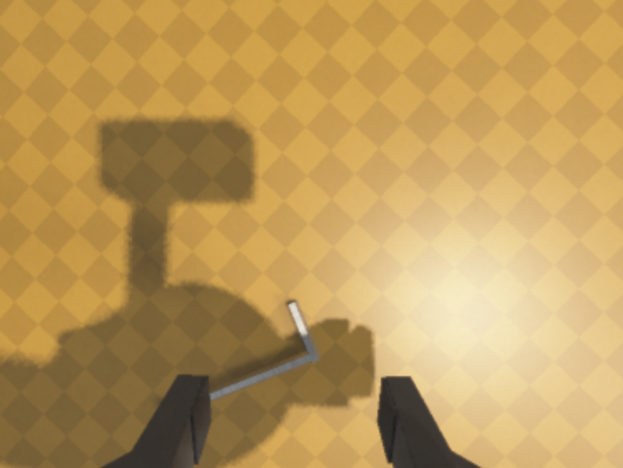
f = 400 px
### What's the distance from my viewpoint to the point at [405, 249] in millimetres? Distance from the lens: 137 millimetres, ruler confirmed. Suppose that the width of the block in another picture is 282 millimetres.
137 millimetres

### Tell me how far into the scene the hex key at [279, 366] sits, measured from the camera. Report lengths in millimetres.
135 millimetres

